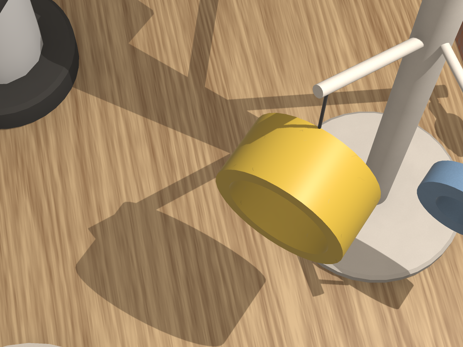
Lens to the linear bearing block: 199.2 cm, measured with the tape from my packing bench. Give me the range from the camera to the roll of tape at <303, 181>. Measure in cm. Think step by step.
Physical size ≈ 9.4 cm
Opposite edges: (239, 144), (360, 229)
Size in the image = √((360 - 239)² + (229 - 144)²) = 148 px
Focal length ≈ 940 px
Distance = focal length · physical size / size in the image = 940 · 9.4 / 148 = 59.7 cm
